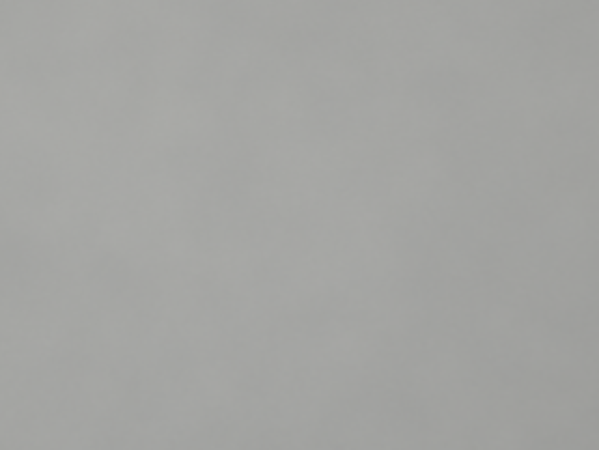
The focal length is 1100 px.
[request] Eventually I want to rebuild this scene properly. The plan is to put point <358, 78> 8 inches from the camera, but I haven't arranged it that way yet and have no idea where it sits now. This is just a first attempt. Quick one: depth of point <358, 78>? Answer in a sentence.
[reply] It's roughly 6.3 inches from the lens.
